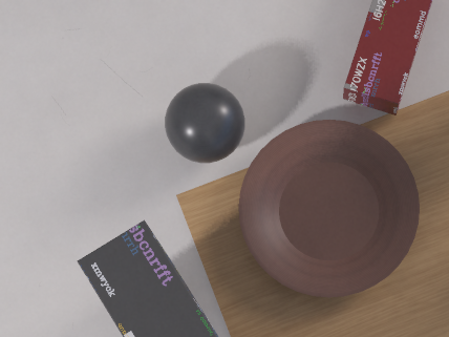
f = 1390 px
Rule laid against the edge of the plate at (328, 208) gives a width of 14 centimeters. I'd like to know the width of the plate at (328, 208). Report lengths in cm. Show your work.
Actual span ≈ 14.0 cm, as given
So the width is 14.0 cm.
